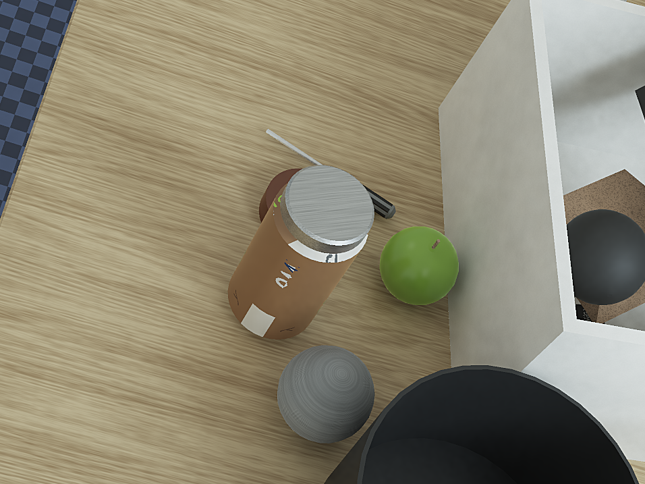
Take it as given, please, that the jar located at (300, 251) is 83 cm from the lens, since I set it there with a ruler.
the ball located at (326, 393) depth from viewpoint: 85 cm
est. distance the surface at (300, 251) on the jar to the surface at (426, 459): 19.3 cm
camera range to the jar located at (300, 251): 83 cm
